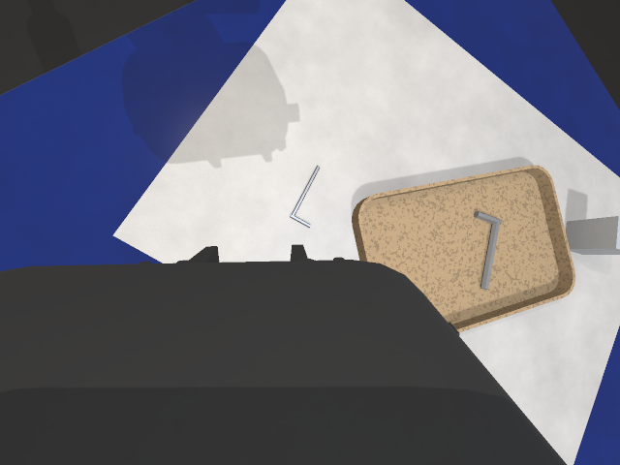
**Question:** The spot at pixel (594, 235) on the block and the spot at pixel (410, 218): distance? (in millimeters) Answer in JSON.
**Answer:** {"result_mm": 200}

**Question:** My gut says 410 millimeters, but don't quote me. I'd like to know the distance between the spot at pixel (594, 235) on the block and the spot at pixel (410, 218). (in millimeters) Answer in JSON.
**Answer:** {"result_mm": 200}

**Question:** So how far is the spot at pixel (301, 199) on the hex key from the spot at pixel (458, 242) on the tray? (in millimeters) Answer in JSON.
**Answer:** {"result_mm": 166}

